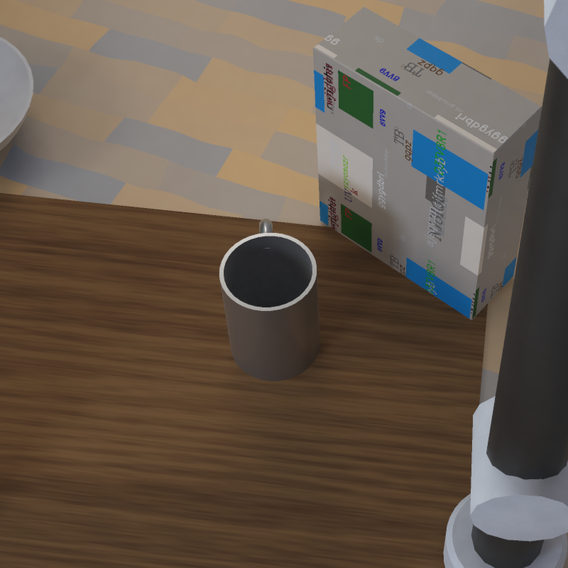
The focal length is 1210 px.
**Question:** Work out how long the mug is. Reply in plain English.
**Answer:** 12 cm, roughly.

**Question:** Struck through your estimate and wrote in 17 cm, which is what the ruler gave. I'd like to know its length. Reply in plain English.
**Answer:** 17 cm, as you mentioned.

